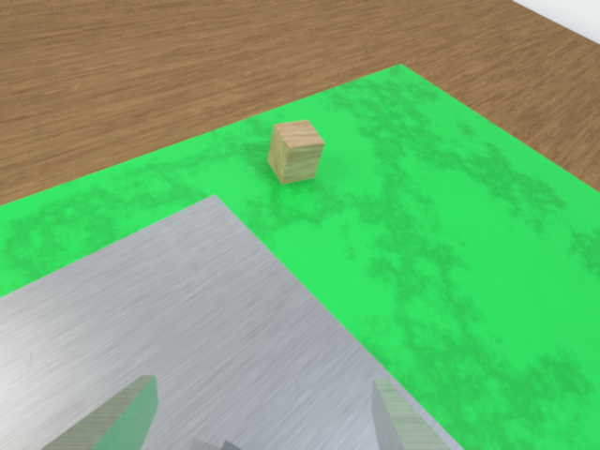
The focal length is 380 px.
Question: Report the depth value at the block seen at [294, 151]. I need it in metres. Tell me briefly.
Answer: Depth: 0.46 m.

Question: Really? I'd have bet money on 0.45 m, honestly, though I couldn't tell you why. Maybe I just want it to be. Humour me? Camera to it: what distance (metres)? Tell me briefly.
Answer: 0.46 m or so.

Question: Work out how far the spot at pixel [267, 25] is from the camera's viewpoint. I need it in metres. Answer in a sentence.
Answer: It's 2.326 m away.

